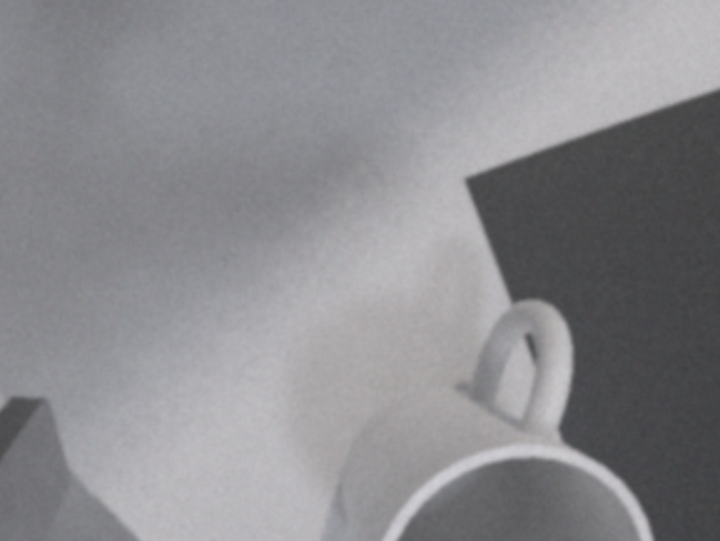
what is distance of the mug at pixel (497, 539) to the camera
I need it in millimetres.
306 mm.
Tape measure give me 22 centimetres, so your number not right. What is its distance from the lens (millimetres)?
220 mm.
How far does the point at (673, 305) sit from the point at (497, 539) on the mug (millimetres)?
85 mm.
